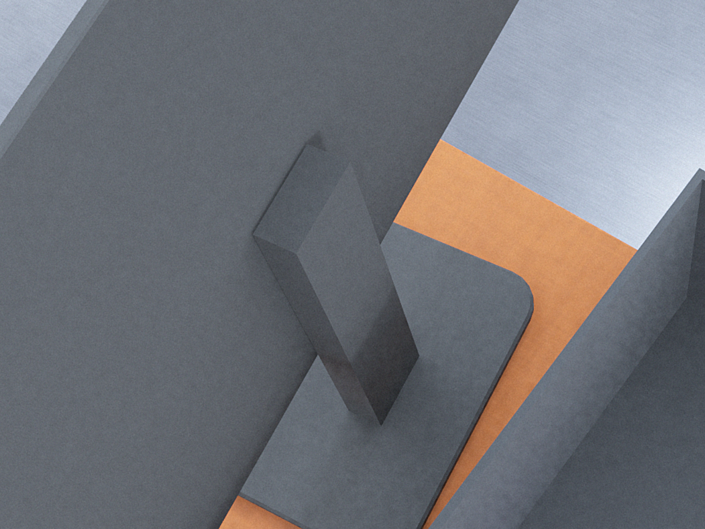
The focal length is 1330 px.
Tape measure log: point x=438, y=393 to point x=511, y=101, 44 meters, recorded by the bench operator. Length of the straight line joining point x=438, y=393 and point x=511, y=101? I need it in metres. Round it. That 44 meters doesn't fit this picture. I'd estimate 0.99 meters.
